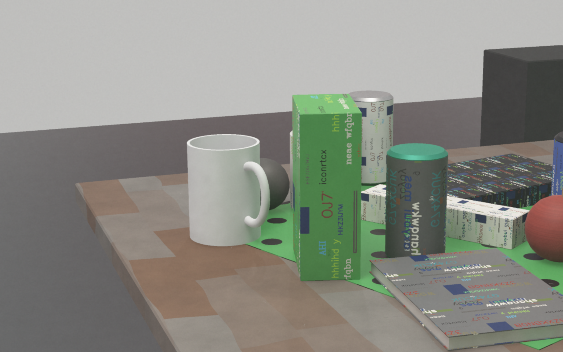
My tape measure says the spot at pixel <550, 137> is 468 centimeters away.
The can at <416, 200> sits 142.4 centimeters from the camera.
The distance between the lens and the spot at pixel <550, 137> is 468 centimeters.
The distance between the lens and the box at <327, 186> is 136.6 centimeters.
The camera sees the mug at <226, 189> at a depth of 151.5 centimeters.
